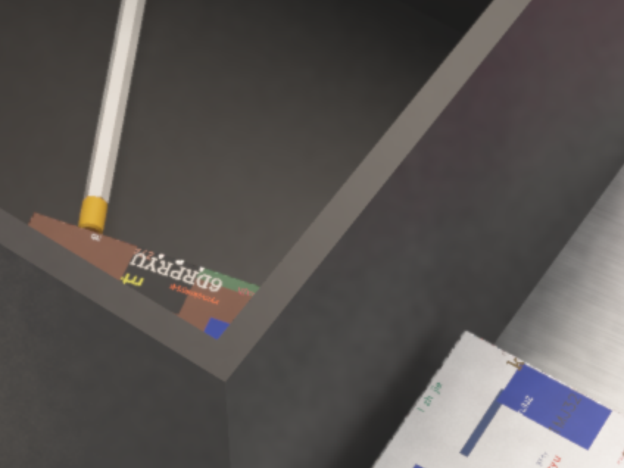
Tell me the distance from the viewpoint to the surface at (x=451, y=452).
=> 671 millimetres
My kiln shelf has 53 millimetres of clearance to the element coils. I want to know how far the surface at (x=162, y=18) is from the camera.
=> 865 millimetres
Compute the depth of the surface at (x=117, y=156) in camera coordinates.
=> 825 millimetres
